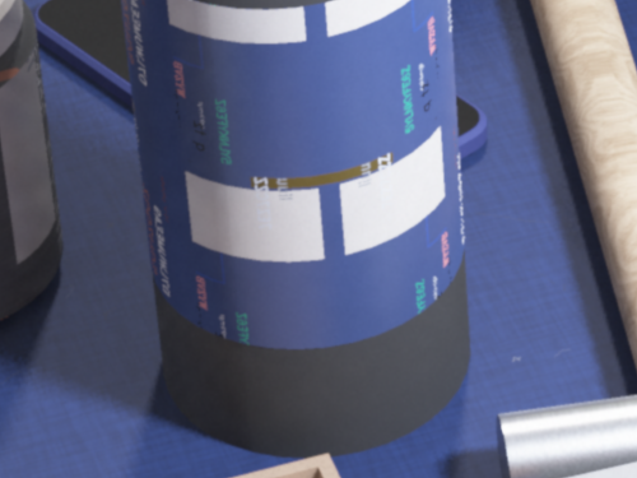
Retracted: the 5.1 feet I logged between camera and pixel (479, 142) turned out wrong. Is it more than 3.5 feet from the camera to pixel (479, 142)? Yes.
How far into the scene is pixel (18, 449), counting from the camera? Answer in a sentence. That's 4.4 feet.
